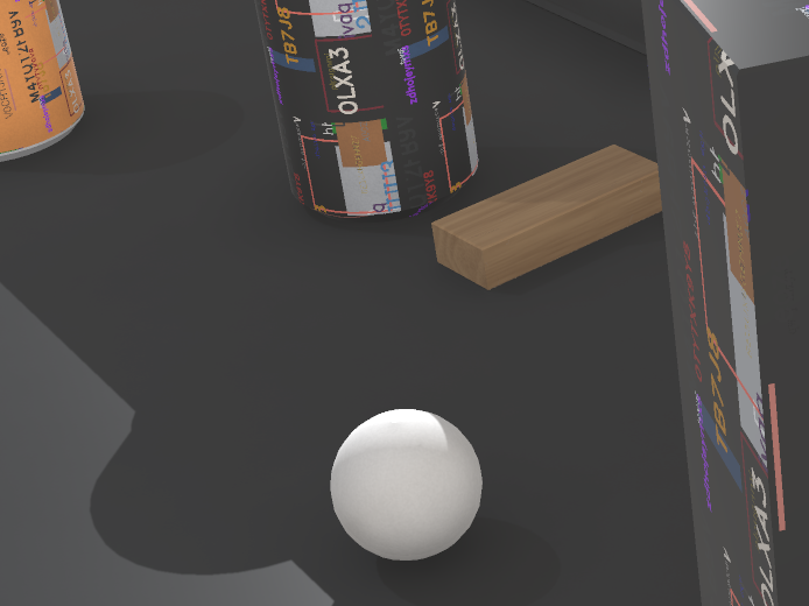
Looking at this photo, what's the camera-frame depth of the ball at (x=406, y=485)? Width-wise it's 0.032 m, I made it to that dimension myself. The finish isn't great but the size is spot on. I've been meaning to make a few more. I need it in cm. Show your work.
Actual span ~ 3.2 cm (from the question)
Opposite edges: (338, 451), (473, 518)
Span in the image = sqrt((473 - 338)**2 + (518 - 451)**2) = 151 px
Focal length ~ 2150 px
Depth = focal length * actual span / span in the image = 2150 * 3.2 / 151 = 45.6 cm
